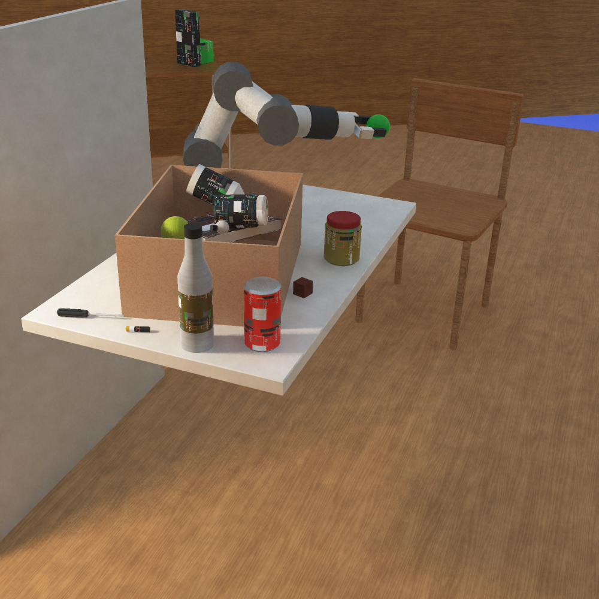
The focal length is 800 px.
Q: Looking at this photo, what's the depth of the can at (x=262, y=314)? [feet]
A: 4.6
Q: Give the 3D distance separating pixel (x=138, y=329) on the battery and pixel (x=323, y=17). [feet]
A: 13.1
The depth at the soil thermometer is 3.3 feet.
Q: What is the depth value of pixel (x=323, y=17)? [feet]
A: 16.5
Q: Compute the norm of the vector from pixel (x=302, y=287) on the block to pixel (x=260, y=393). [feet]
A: 3.6
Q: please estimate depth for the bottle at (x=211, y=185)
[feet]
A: 5.6
